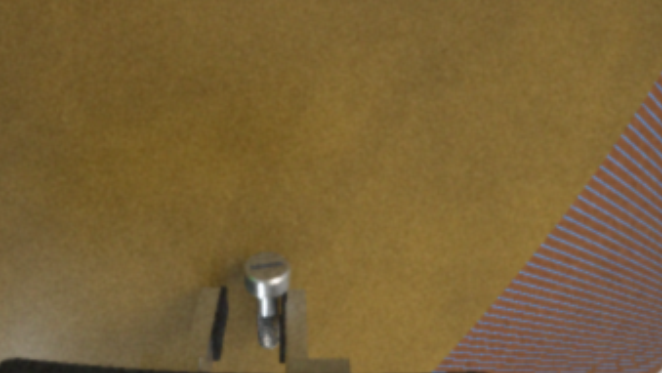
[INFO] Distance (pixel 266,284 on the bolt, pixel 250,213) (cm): 2.2
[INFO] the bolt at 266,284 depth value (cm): 14.9
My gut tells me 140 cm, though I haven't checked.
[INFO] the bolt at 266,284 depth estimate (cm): 14.9
